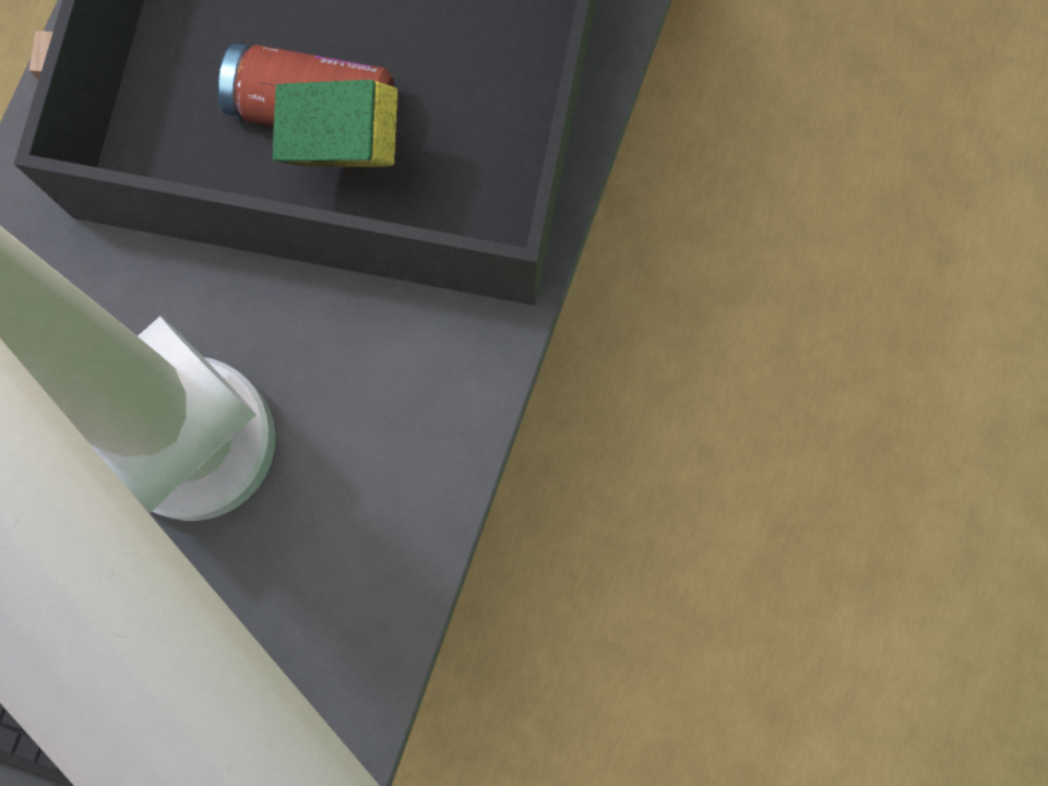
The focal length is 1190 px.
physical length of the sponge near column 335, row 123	99mm
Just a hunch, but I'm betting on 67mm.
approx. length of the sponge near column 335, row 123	99mm
